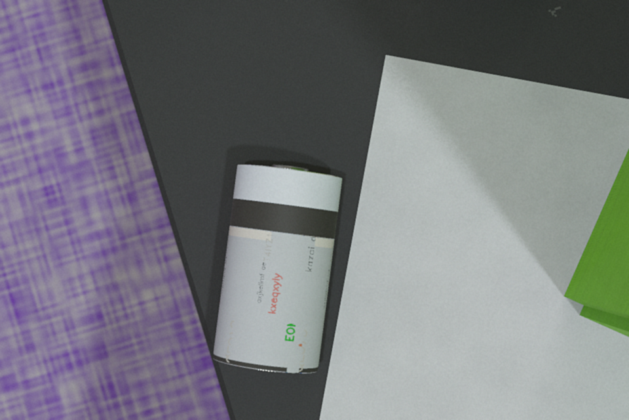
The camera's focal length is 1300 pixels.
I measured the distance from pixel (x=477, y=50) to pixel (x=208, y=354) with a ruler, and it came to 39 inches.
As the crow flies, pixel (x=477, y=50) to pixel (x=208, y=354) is 39 inches.
